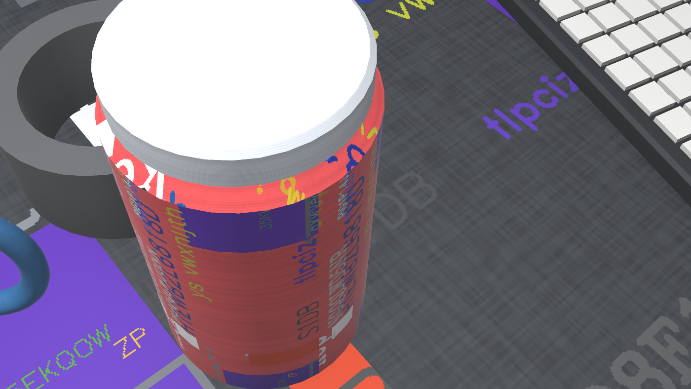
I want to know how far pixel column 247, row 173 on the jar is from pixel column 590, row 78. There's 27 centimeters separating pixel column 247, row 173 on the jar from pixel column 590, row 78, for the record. 27 centimeters
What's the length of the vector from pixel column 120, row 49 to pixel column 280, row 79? 4.6 centimeters
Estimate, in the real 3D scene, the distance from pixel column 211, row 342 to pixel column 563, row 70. 25.7 centimeters
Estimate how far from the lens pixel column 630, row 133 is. 39.2 centimeters
